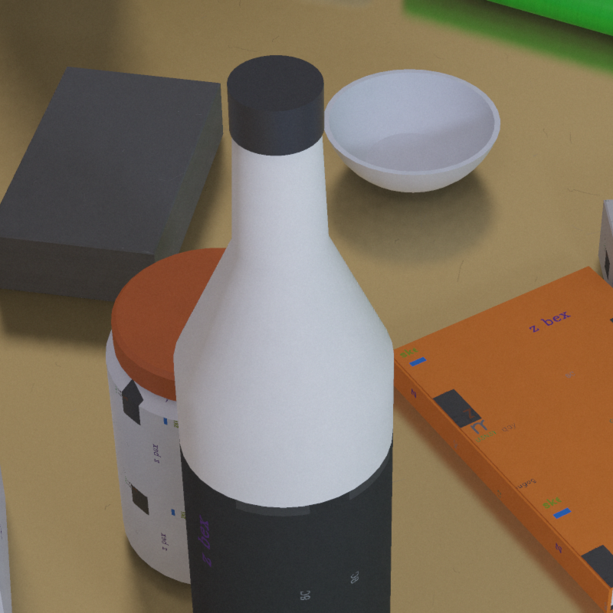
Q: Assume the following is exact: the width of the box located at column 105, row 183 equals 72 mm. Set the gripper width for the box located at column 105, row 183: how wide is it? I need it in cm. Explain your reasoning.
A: Real span = 7.2 cm (given)
No estimate is needed, so the answer is 7.2 cm.
